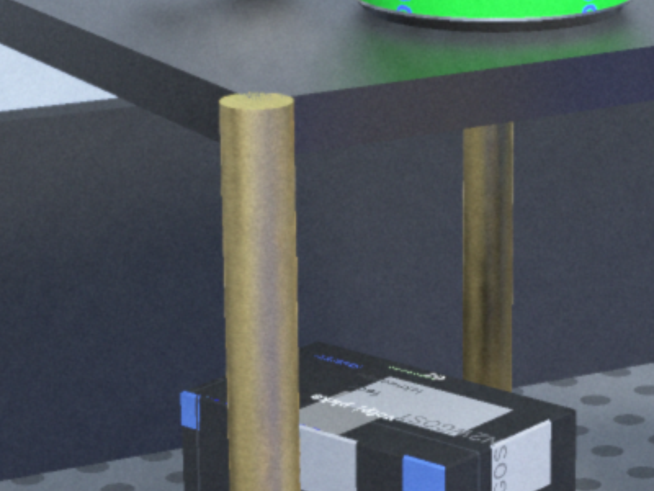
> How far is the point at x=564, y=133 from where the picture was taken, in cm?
About 135.8 centimetres.
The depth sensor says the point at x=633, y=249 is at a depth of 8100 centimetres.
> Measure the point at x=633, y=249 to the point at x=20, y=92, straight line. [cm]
About 255.6 centimetres.
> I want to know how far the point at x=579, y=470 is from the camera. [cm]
About 108.9 centimetres.
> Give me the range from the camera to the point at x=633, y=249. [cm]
Roughly 139.5 centimetres. The 8100 centimetres figure must have the wrong number or unit.
